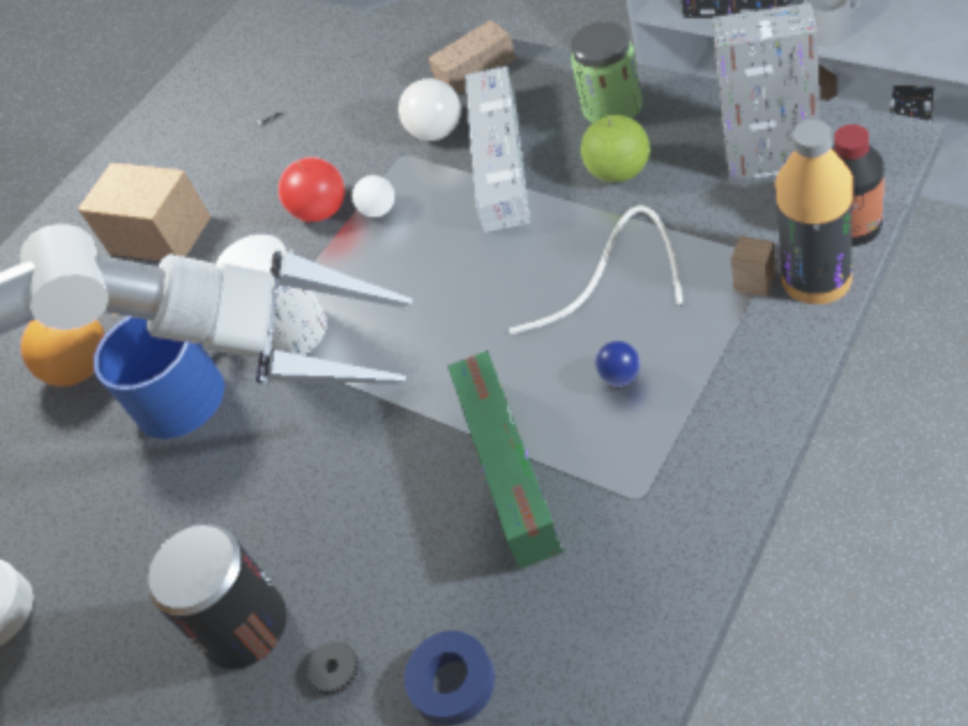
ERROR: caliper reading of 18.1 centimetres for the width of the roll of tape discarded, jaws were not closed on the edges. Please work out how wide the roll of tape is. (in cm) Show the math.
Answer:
Distance ≈ 89.1 cm
Edge pixels: (406, 678), (494, 678)
Apparent size = 494 - 406 = 88 px
Focal length ≈ 1190 px
Real size = distance × apparent size / focal length = 89.1 × 88 / 1190 = 6.6 cm
